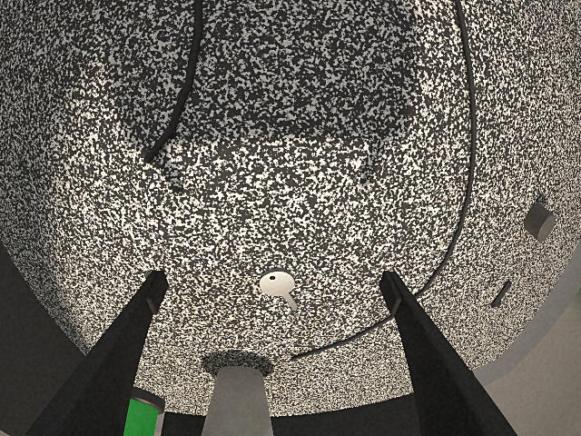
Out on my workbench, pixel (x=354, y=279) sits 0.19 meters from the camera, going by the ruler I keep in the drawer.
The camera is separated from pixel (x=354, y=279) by 0.19 meters.
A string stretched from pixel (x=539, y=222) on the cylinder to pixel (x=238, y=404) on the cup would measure 0.33 meters.
